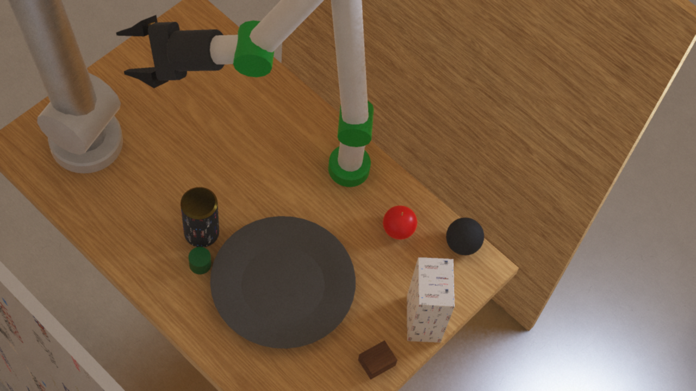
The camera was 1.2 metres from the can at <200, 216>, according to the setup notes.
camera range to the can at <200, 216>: 1.2 metres
